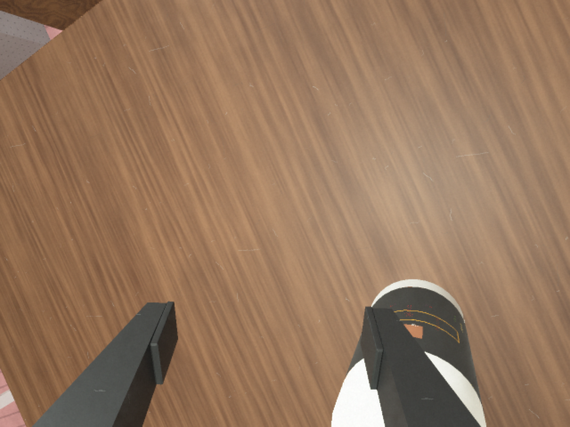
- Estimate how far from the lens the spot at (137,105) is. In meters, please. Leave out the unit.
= 0.308
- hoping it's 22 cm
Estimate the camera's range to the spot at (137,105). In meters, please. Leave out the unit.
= 0.308
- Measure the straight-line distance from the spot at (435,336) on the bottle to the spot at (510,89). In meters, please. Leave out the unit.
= 0.142
